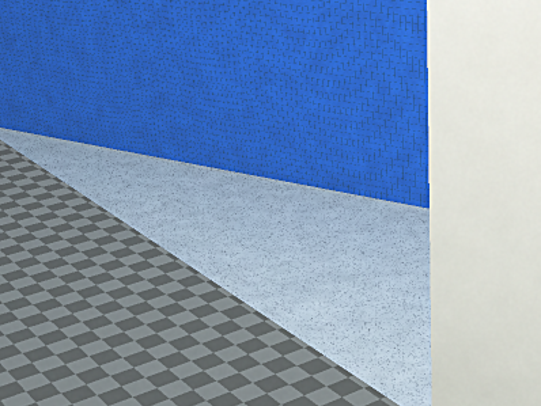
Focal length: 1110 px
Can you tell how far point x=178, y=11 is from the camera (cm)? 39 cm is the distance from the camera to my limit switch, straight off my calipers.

That's 376.4 cm.

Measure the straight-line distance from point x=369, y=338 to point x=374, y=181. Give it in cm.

That's roughly 93.4 cm.

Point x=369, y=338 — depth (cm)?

It's 267.8 cm away.

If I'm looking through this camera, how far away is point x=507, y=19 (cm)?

Somewhere near 102.3 cm.

